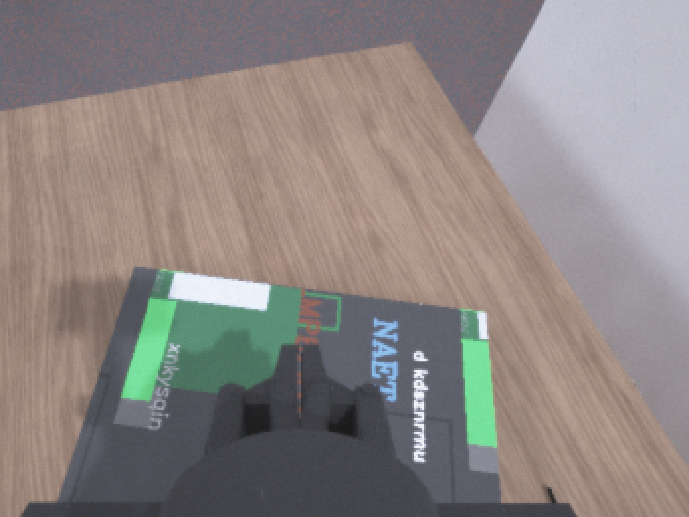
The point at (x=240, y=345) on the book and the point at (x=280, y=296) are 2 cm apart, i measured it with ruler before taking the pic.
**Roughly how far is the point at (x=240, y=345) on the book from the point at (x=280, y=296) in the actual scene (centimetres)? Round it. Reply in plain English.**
The Euclidean distance from the point at (x=240, y=345) on the book to the point at (x=280, y=296) measures 2 cm.

